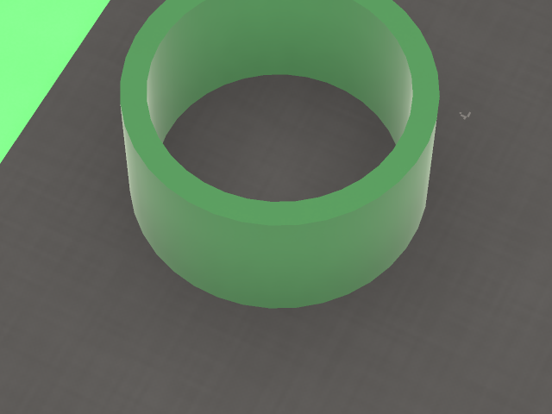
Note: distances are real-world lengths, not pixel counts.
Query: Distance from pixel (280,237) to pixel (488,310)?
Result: 7.4 cm
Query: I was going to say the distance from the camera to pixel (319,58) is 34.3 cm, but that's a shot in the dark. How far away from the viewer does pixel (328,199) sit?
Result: 56.3 cm
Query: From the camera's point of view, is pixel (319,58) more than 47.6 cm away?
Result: yes
